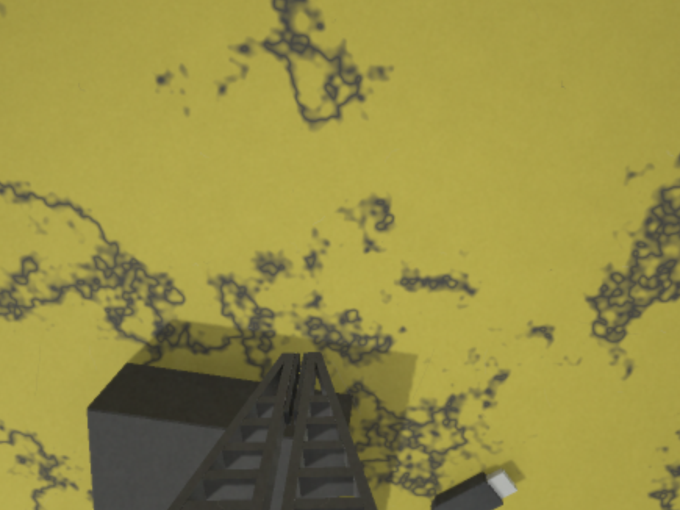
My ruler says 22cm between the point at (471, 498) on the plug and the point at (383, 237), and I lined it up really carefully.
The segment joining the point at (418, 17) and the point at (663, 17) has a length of 13.7cm.
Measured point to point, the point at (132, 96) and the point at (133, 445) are 22.2cm apart.
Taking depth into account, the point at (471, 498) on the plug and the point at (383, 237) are 22cm apart.
